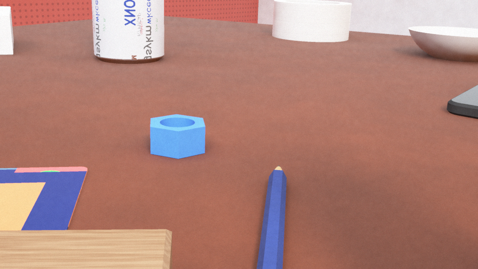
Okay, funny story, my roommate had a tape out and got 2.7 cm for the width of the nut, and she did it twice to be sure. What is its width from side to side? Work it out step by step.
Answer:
True size = 2.7 cm (from the question)
There's nothing to calculate: the width is 2.7 cm.
